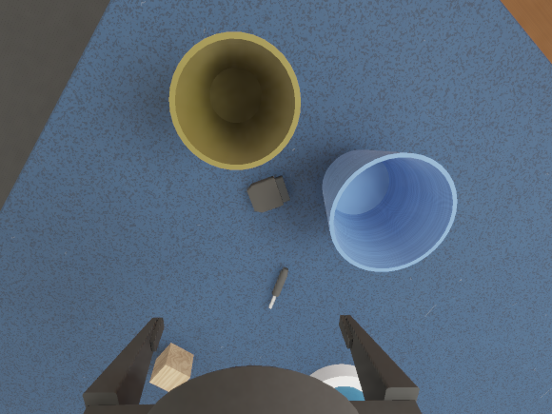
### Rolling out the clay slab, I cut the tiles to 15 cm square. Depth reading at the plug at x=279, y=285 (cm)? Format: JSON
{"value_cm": 33.2}

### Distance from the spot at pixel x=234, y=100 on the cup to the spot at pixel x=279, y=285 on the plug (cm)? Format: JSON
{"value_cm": 18.3}

